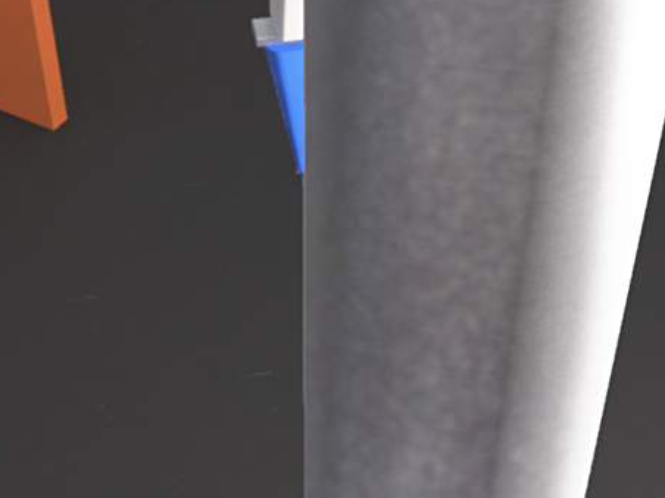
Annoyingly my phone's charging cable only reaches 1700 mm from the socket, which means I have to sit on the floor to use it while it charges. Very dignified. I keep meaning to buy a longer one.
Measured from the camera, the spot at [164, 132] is 2180 mm away.
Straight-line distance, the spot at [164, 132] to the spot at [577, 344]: 1962 mm.
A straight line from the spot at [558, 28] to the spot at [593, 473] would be 1536 mm long.
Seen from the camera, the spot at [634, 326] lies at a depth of 1869 mm.
